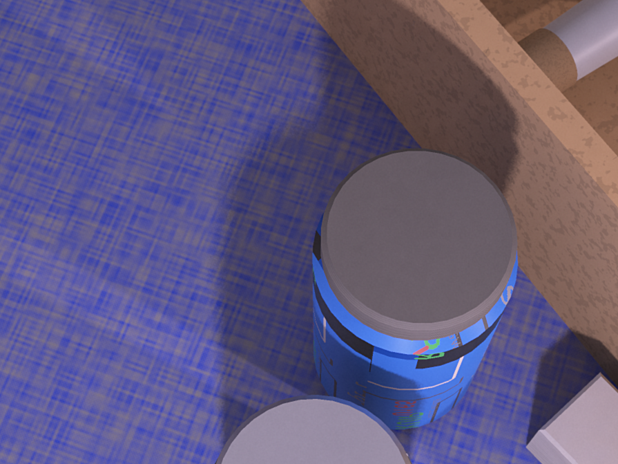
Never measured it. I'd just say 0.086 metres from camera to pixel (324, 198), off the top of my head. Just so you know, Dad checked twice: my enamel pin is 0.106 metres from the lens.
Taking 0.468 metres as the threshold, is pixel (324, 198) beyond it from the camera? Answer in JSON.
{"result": true}

